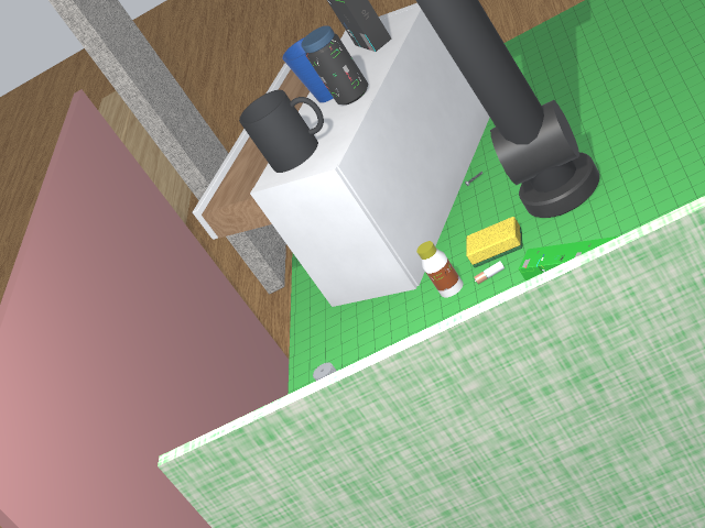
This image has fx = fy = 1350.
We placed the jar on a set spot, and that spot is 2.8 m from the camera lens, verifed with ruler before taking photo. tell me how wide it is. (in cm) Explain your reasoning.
Distance = 280.0 cm (your figure)
Endpoints: (319, 75), (349, 56)
Apparent span = √((349 - 319)² + (75 - 56)²) = 36 px
True span = distance × apparent span / focal length = 280.0 × 36 / 1350 = 7.5 cm
